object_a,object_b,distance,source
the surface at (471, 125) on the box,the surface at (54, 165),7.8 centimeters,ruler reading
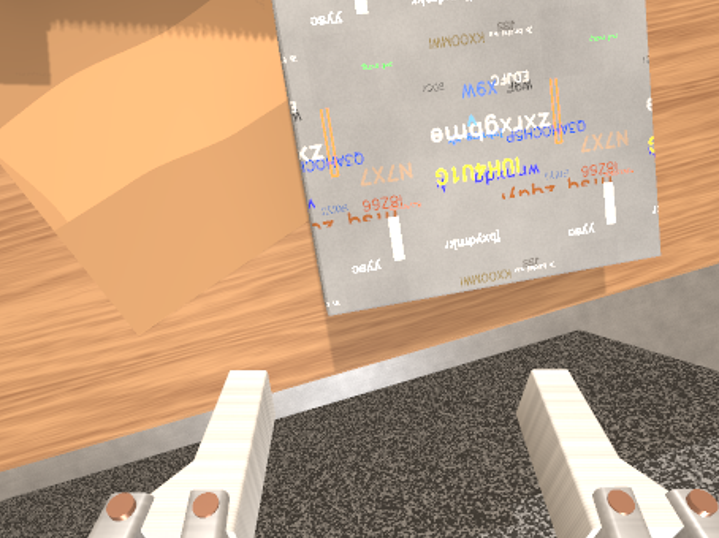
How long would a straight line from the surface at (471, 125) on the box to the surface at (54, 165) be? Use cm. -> 7.8 cm
